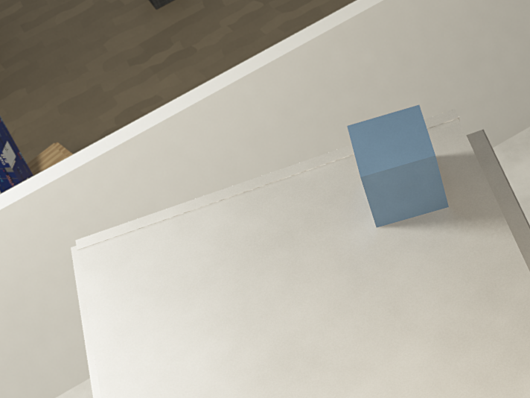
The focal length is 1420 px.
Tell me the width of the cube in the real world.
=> 0.04 m
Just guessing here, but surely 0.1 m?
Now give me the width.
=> 0.04 m
